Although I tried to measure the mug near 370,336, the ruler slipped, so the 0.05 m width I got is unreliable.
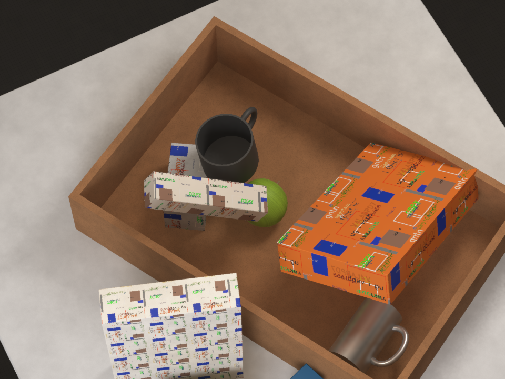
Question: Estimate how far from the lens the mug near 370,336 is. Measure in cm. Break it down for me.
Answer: True size ≈ 9.7 cm
Endpoints: (349, 320), (400, 356)
Size in the image = sqrt((400 - 349)^2 + (356 - 320)^2) = 62 px
Focal length ≈ 1730 px
Depth = focal length * true size / size in the image = 1730 * 9.7 / 62 = 270.7 cm
